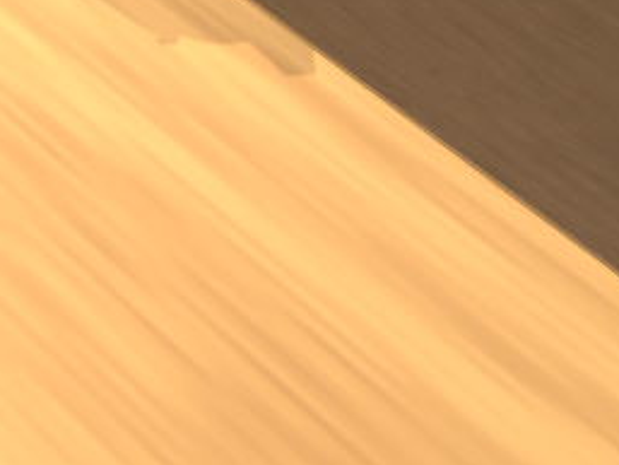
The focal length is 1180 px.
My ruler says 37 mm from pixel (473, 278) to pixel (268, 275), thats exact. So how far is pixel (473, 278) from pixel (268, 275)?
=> 37 mm
